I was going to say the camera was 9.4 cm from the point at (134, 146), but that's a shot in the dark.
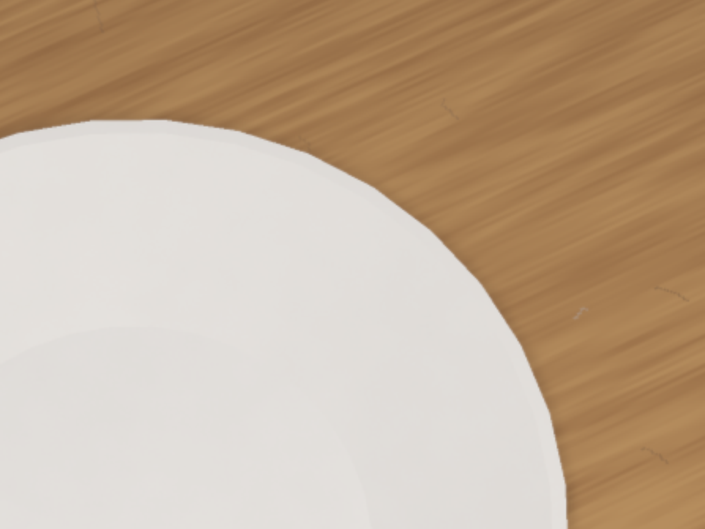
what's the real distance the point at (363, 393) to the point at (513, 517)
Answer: Around 4.4 cm.
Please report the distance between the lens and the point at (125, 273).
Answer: Around 60.8 cm.
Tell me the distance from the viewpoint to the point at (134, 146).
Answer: Around 60.4 cm.
